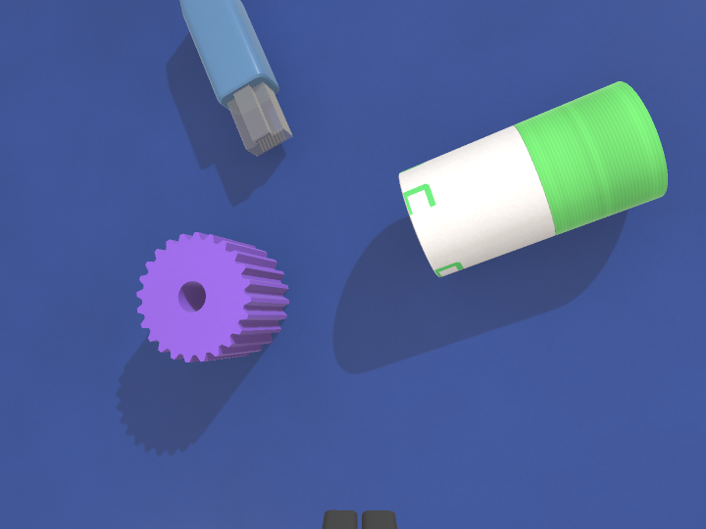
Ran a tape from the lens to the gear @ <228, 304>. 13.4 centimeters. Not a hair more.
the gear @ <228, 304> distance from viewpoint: 13.4 centimeters
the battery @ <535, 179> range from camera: 11.4 centimeters
